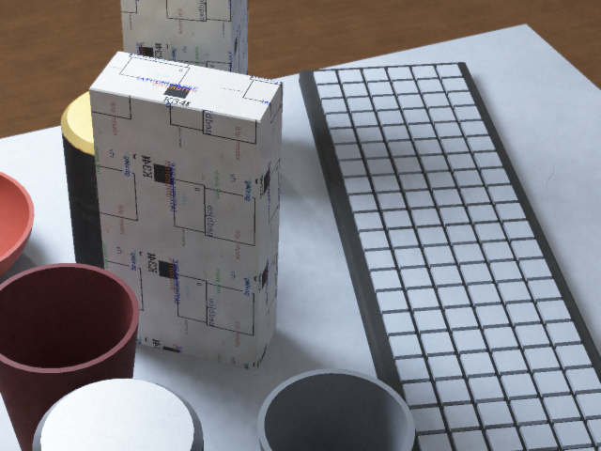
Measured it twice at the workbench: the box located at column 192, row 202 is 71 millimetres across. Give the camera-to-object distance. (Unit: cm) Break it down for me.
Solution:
True size ≈ 7.1 cm (from the question)
Edges: (100, 208), (279, 214)
Size in the image = √((279 - 100)² + (214 - 208)²) = 179 px
Focal length ≈ 1260 px
Distance from the camera = focal length × true size / size in the image = 1260 × 7.1 / 179 = 50.0 cm
